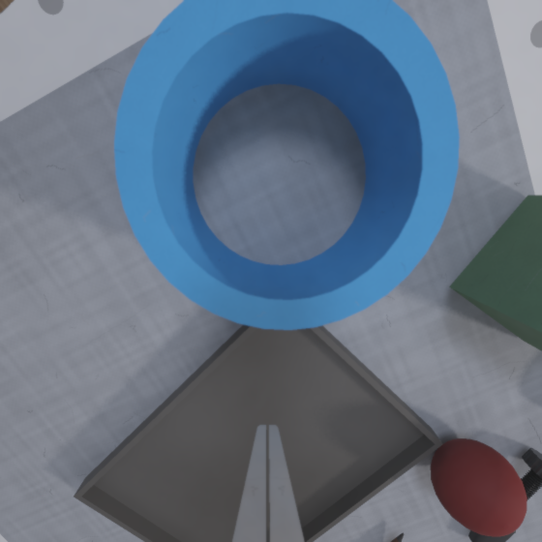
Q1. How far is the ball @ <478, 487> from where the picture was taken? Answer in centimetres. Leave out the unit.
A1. 13.3

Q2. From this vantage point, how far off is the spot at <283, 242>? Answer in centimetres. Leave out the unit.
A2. 13.6

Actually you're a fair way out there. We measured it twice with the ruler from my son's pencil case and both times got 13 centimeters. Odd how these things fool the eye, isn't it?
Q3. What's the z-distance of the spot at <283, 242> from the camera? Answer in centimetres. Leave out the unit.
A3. 13

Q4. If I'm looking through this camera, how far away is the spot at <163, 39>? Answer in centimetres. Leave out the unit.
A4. 7.1

